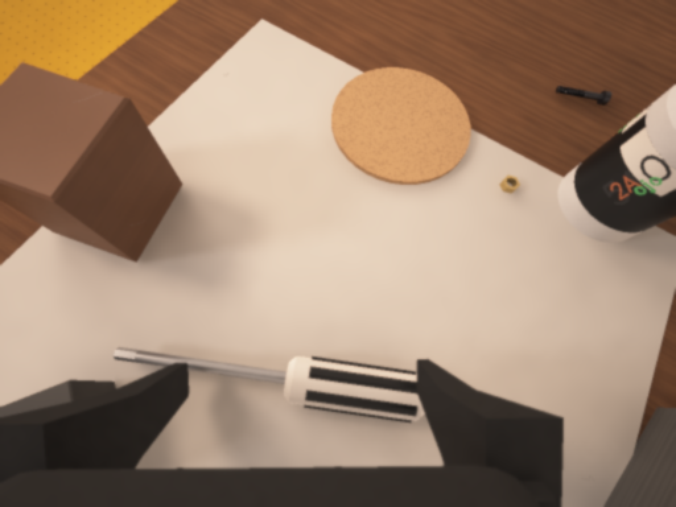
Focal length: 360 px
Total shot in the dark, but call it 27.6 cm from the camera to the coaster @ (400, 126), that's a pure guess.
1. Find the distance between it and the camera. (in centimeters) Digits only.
23.3
